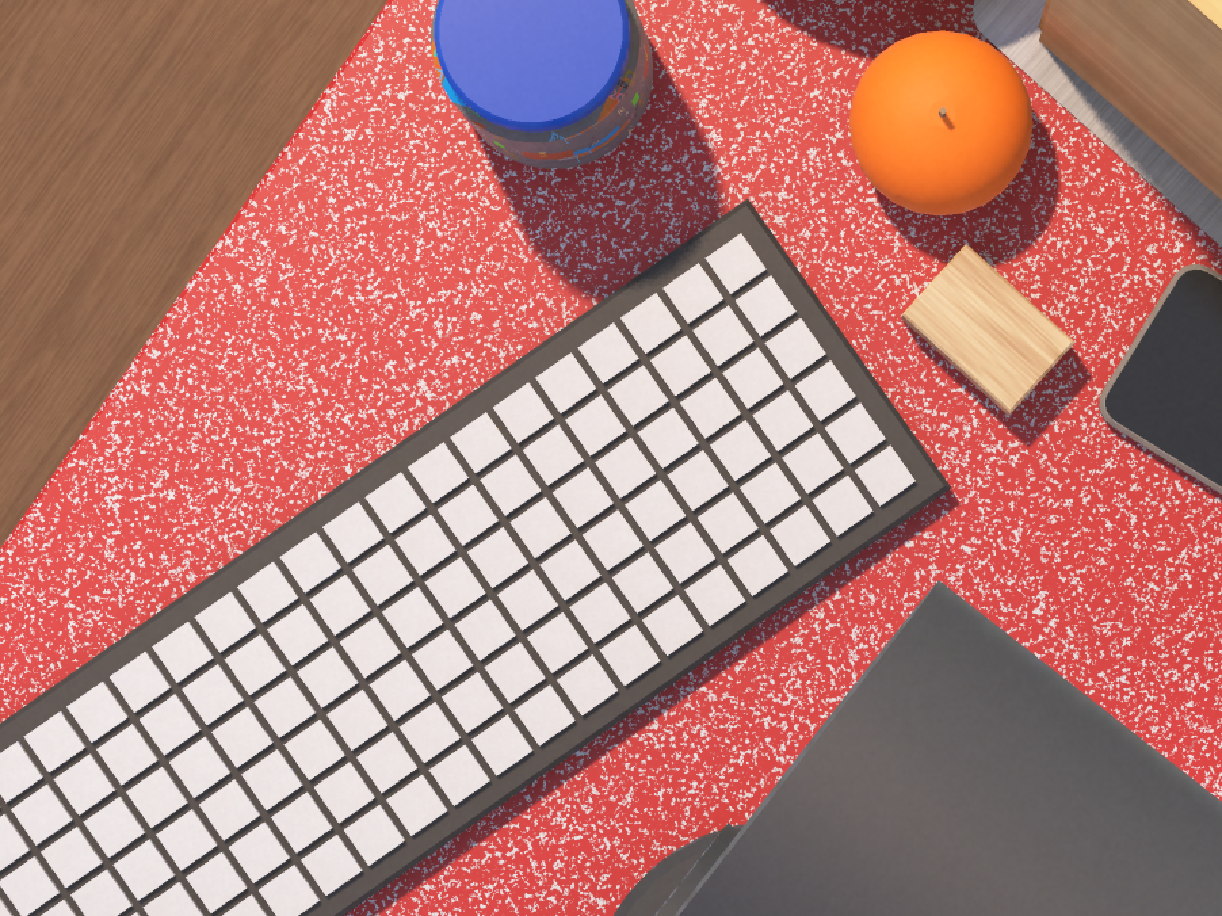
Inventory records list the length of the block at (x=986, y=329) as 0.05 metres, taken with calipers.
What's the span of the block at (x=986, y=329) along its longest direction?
0.05 metres
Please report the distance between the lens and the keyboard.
1.53 metres
